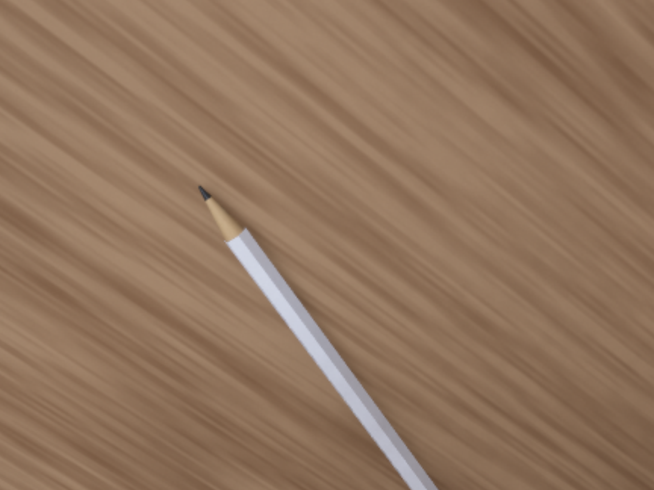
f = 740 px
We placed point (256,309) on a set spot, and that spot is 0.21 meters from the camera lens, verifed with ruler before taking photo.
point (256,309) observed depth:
0.21 meters
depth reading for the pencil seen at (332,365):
0.208 meters
